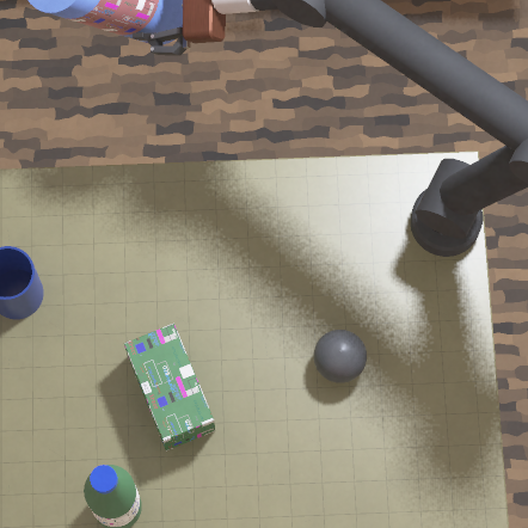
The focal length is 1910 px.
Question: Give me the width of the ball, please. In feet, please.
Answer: 0.2

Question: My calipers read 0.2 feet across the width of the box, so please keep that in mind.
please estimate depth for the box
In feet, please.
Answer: 7.1

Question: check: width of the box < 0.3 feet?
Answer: Yes.

